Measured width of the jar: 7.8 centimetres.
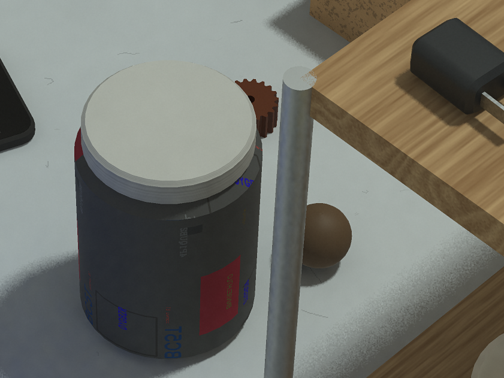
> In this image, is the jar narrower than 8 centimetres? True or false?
true
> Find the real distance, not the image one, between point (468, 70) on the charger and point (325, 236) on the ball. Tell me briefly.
26.4 centimetres
